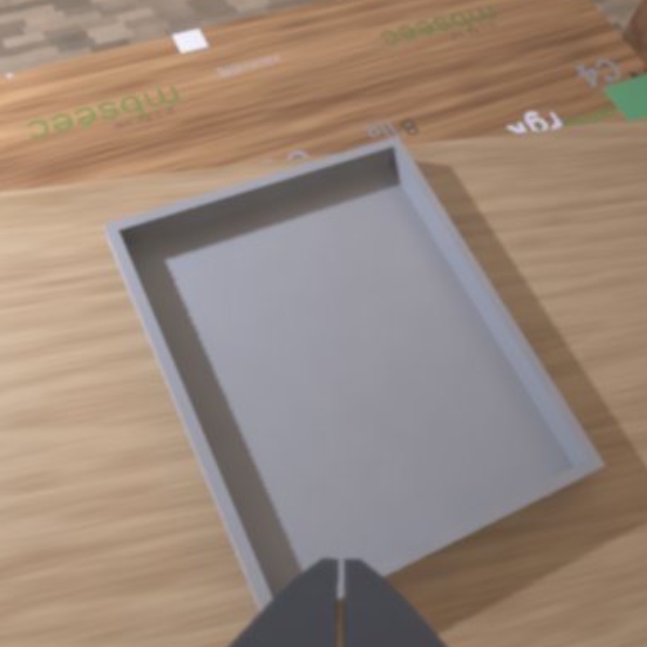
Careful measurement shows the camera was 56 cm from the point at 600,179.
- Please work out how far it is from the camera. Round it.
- 56 cm
